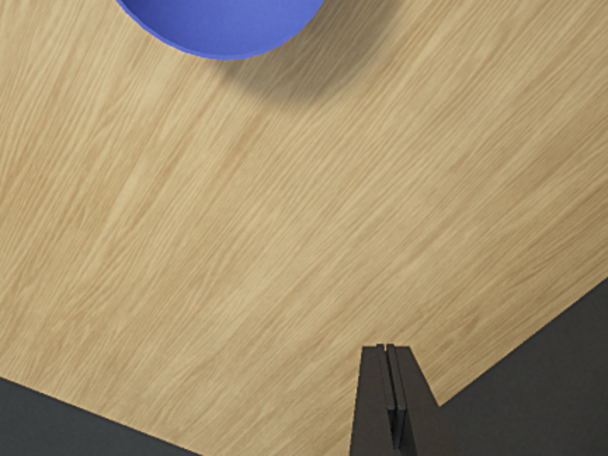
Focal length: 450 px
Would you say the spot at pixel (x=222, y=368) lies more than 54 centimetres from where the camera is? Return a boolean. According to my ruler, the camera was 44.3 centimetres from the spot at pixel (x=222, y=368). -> false
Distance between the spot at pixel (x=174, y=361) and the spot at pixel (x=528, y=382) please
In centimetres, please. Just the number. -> 33.2
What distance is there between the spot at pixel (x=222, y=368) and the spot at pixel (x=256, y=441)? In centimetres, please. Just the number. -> 11.9
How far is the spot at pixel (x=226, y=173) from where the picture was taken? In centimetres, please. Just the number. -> 34
